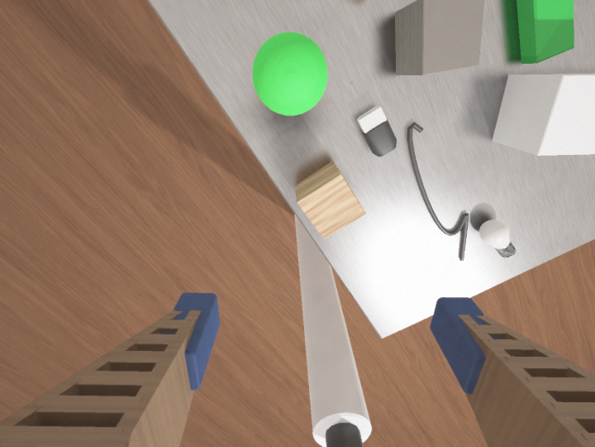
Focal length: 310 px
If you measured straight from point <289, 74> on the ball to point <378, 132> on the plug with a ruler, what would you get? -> 10.4cm
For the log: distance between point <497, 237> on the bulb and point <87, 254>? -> 144.5cm
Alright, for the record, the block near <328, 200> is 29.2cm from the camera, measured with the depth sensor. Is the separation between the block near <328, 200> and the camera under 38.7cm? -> Yes
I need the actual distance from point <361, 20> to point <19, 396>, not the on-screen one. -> 238.5cm
